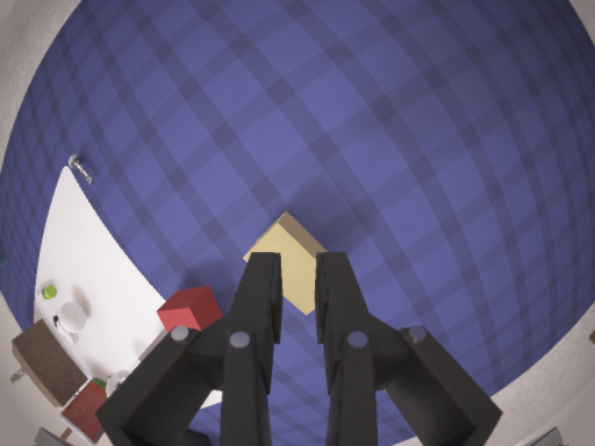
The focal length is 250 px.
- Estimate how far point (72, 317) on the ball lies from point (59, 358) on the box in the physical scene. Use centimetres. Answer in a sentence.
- The segment joining point (59, 358) on the box and point (72, 317) on the ball has a length of 22.3 cm.
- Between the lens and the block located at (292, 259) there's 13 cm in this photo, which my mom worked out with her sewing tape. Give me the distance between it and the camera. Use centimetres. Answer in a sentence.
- The block located at (292, 259) is at a depth of 13 cm.
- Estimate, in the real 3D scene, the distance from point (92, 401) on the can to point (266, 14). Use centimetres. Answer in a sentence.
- Measured point to point, point (92, 401) on the can and point (266, 14) are 51.2 cm apart.
